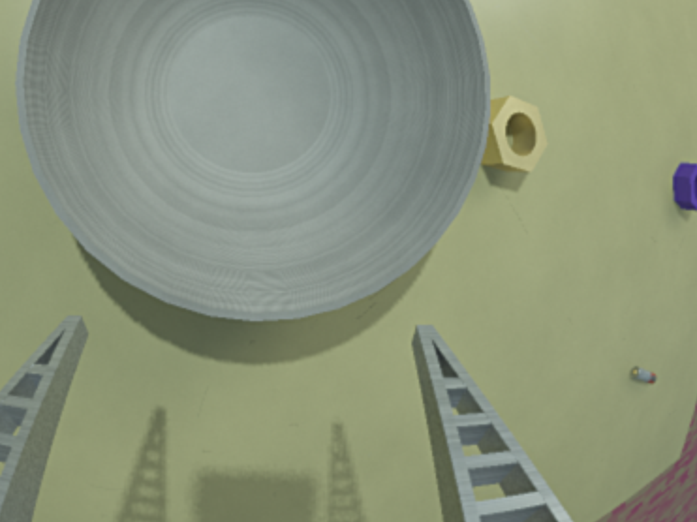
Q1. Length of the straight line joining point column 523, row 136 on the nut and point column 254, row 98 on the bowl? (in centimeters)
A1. They're about 15.6 cm apart.

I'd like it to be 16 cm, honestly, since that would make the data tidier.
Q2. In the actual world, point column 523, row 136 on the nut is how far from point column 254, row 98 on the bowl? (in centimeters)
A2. About 15.6 cm apart.

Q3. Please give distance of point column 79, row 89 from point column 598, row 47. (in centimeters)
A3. 33.7 cm or so.

